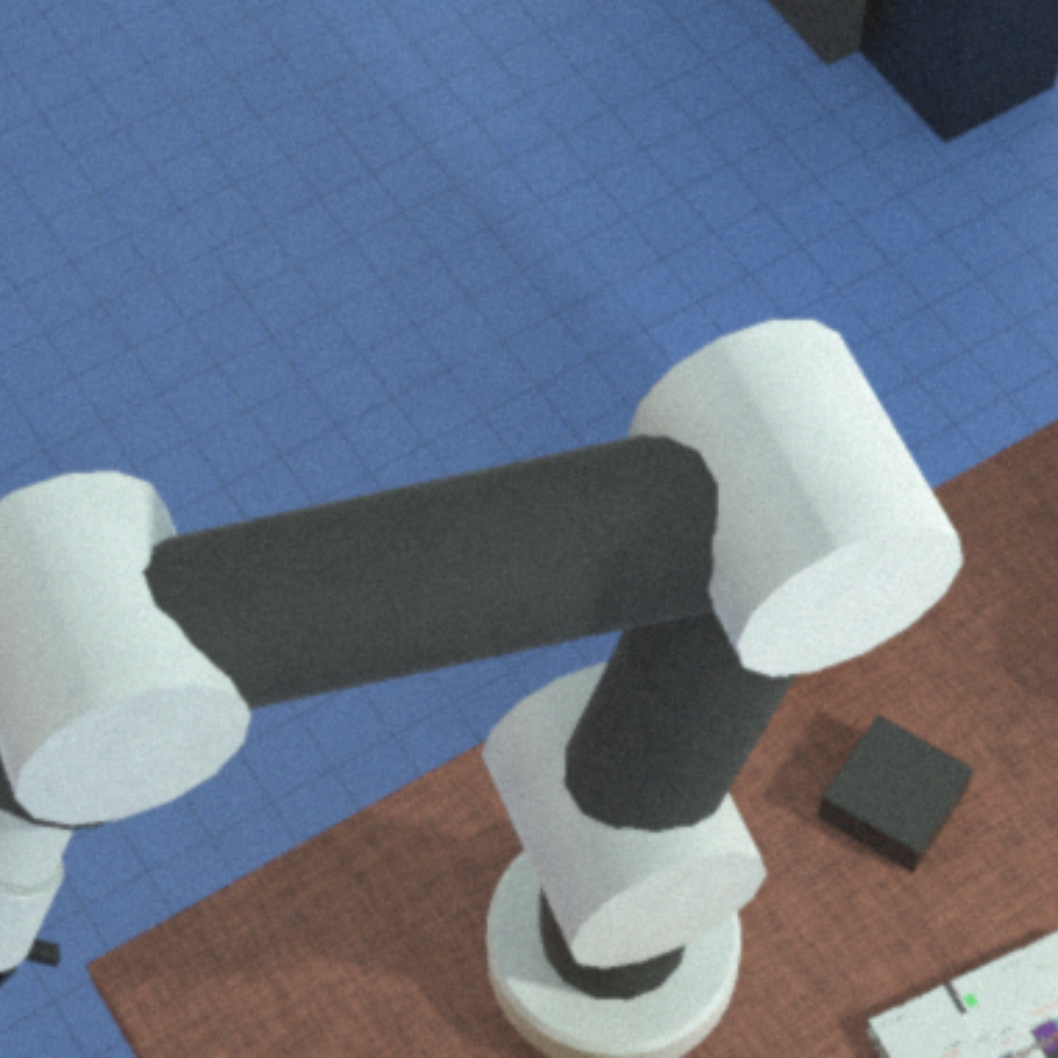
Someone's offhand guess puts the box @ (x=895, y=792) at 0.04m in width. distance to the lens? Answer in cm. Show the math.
Actual span ≈ 6.5 cm
Edge pixels: (846, 763), (946, 823)
Apparent span = √((946 − 846)² + (823 − 763)²) = 117 px
Focal length ≈ 2890 px
Distance from the camera = focal length × actual span ÷ apparent span = 2890 × 6.5 ÷ 117 = 160.6 cm
